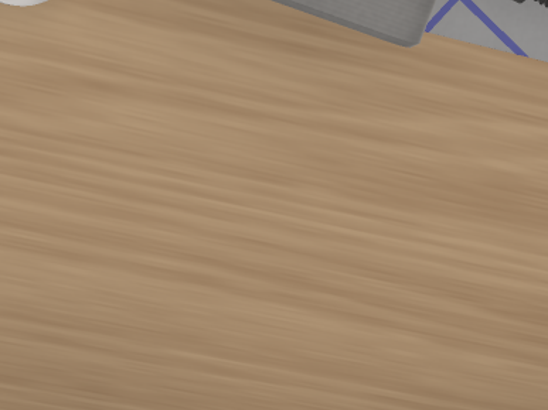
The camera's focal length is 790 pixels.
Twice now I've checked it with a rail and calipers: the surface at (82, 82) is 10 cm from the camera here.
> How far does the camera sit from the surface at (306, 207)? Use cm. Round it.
11
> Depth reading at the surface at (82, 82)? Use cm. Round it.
10
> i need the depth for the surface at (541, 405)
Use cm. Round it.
12
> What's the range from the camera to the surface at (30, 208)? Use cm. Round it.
11
